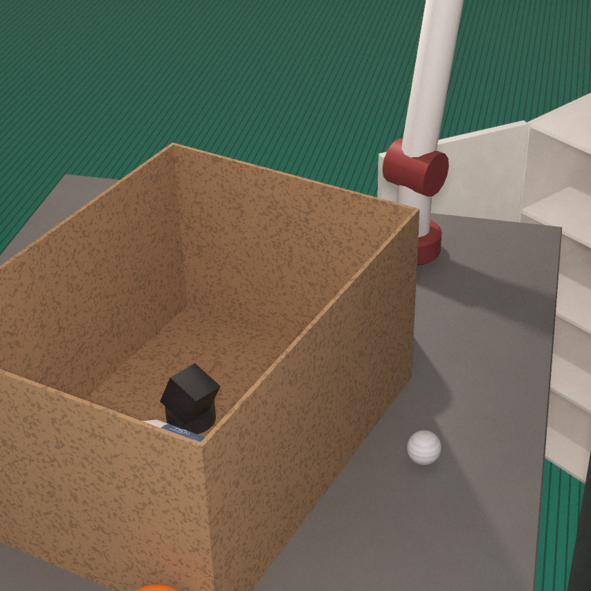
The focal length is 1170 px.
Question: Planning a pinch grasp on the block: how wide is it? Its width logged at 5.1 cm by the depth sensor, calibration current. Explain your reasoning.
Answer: Physical size = 5.1 cm (given)
There's nothing to calculate: the width is 5.1 cm.
